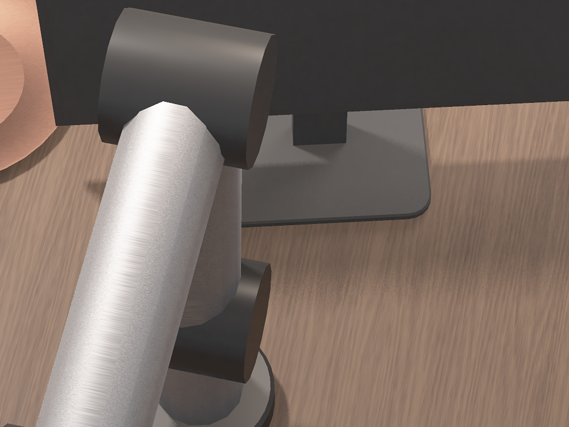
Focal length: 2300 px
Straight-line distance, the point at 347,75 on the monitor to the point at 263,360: 0.29 m.
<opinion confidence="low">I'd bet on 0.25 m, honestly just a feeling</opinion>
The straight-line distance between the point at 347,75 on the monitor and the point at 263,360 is 0.29 m.
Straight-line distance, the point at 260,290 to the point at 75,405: 0.39 m.
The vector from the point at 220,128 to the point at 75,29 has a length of 0.43 m.
